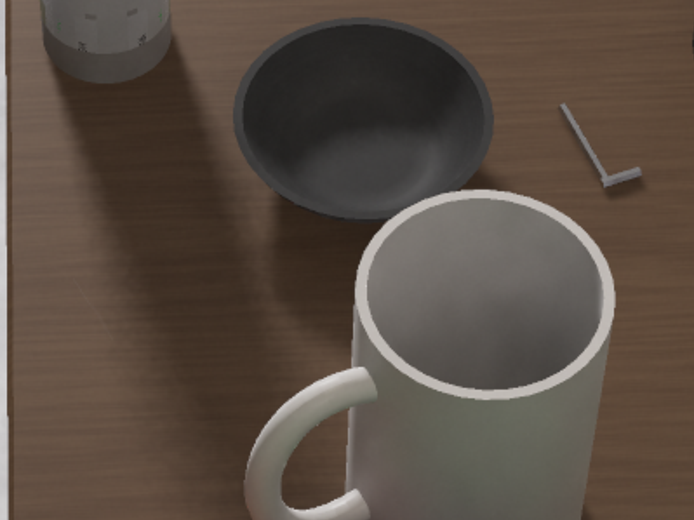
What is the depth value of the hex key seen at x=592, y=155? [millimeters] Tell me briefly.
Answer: The hex key seen at x=592, y=155 is at a depth of 1002 mm.
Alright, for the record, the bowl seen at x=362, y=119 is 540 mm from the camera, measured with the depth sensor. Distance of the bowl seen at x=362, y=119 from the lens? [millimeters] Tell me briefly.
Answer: Along the camera's viewing axis, the bowl seen at x=362, y=119 is 540 mm out.
